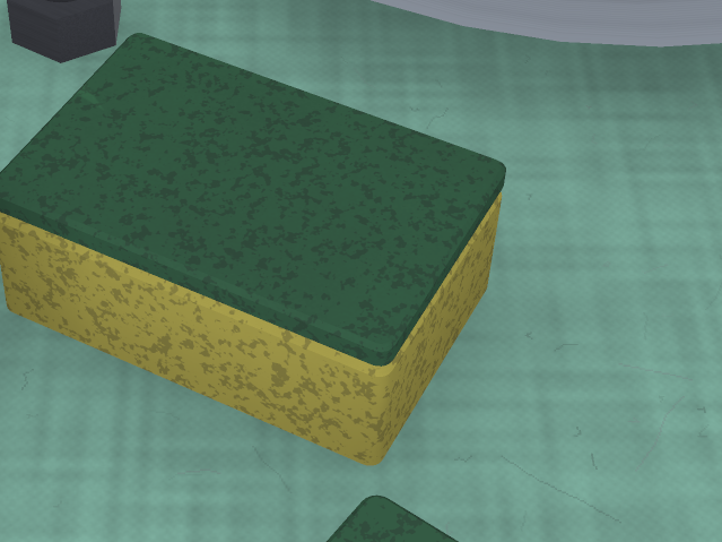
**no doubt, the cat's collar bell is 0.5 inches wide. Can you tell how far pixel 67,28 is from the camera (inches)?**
15 inches

